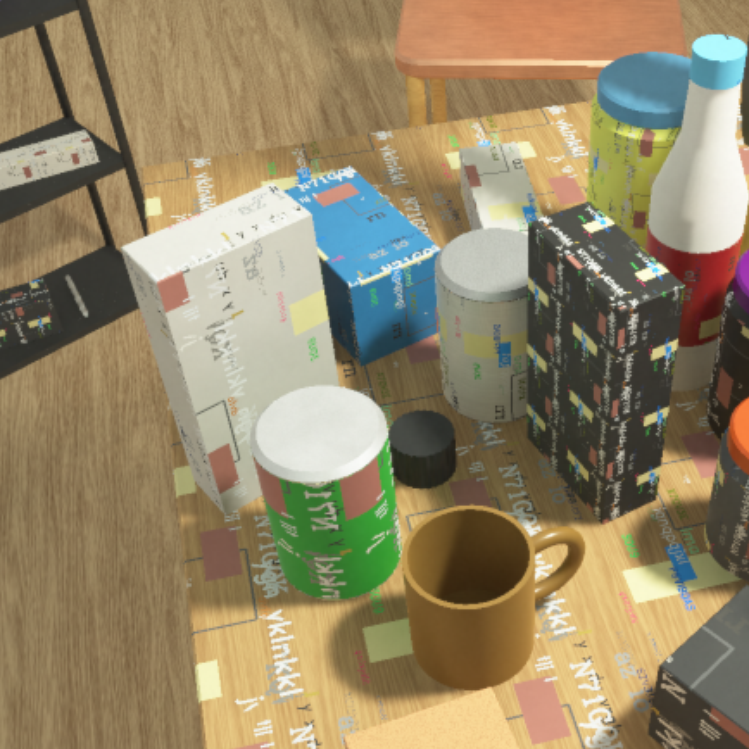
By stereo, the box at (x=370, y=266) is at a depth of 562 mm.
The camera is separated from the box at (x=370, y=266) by 562 mm.
